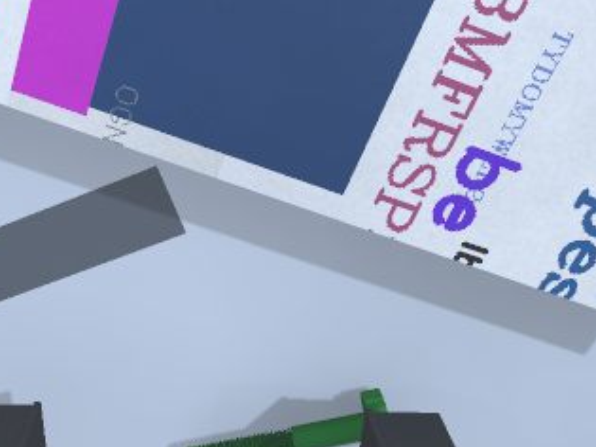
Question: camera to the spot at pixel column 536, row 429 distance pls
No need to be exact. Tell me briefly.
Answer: Close to 16 cm.

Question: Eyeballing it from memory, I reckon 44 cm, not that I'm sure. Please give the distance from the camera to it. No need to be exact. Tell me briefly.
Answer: Maybe 16 cm.

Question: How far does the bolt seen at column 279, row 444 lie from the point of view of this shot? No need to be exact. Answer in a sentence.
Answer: I'd estimate 14 cm.

